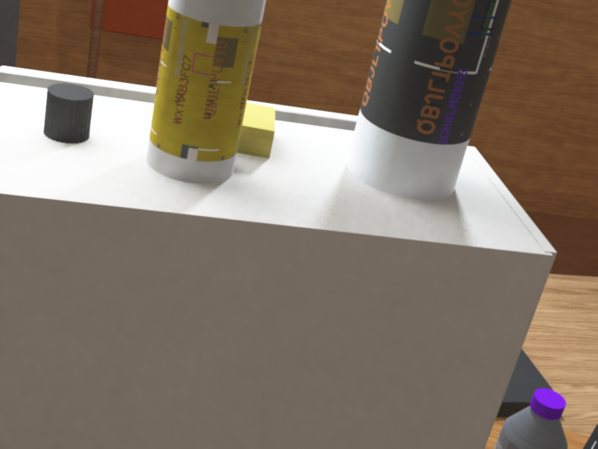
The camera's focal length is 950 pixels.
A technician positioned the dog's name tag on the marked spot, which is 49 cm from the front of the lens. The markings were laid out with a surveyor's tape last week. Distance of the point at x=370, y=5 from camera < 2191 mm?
No.
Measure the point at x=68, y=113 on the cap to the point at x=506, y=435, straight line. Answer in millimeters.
Approx. 525 mm.
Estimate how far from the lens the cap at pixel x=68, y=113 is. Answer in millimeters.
Approx. 581 mm.
